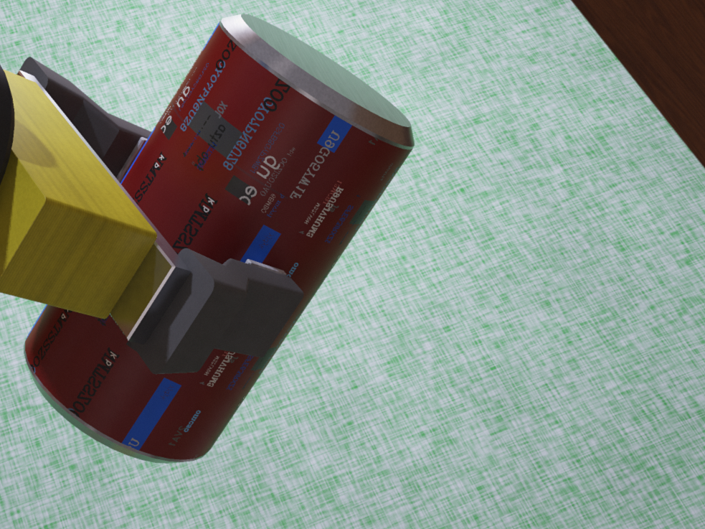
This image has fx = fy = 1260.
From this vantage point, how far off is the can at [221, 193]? approximately 34 centimetres
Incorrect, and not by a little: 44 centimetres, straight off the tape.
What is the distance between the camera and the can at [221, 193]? 44 centimetres
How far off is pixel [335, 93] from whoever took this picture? approximately 43 centimetres
